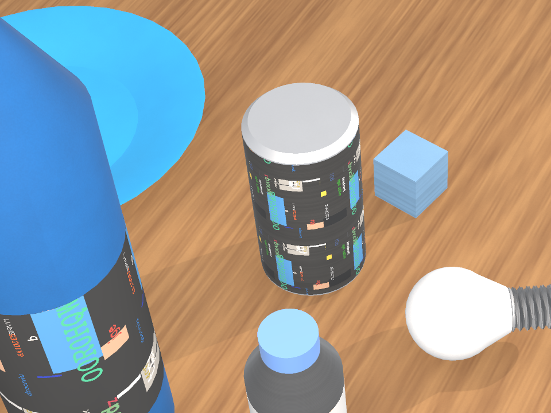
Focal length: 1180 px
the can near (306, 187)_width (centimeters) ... 6.4
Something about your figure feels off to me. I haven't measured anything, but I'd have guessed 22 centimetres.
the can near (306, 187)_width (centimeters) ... 6.4
